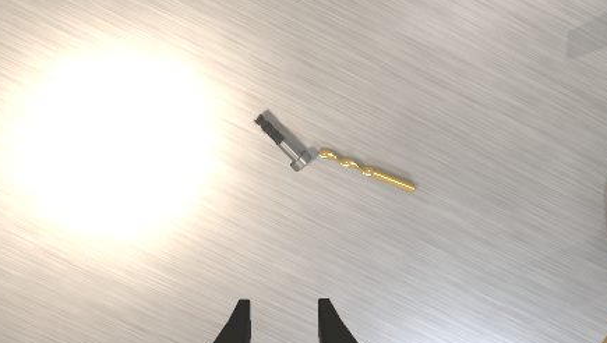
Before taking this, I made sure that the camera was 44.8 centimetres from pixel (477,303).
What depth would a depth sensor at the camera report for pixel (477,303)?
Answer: 44.8 centimetres
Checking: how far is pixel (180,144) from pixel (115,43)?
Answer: roughly 8.9 centimetres
